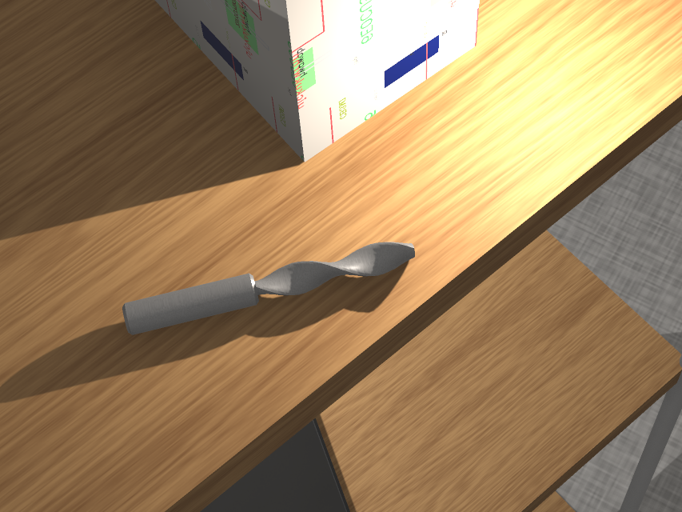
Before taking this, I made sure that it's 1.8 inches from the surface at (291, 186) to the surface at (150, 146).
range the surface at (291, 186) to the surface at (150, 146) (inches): 1.8
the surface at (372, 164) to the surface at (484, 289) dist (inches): 13.7
